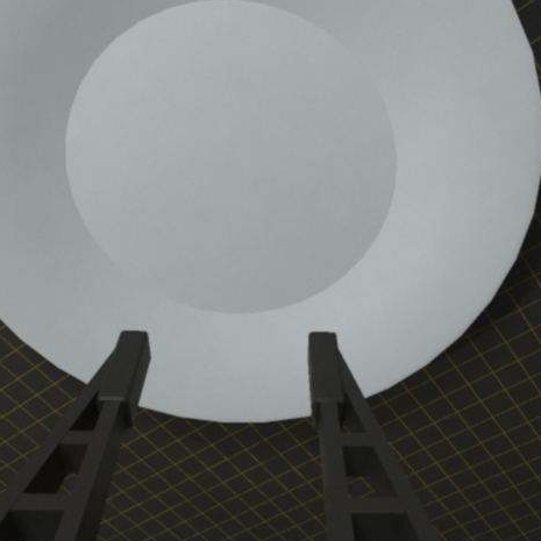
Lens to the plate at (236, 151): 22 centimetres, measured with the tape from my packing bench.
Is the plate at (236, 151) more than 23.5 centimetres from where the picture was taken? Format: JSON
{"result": false}
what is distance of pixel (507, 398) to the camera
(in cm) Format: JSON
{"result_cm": 27.9}
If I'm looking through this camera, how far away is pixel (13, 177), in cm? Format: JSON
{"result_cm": 22.1}
